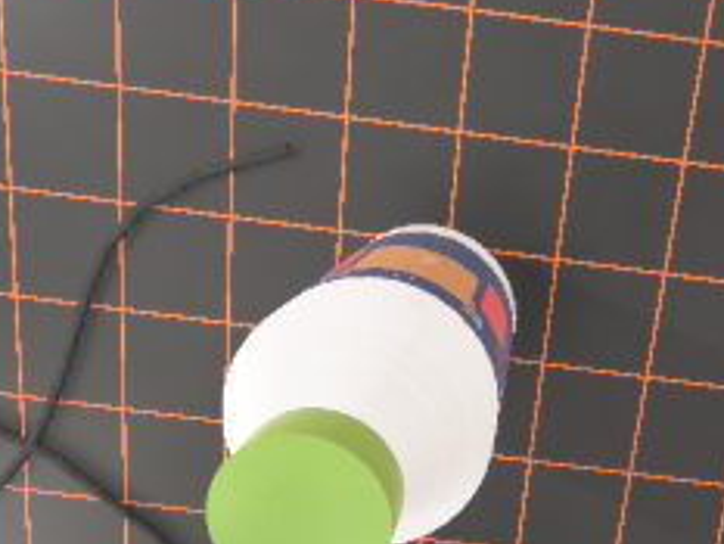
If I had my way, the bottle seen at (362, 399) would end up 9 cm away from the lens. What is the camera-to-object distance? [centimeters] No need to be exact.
16 cm
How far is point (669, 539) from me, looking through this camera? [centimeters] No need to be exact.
29 cm
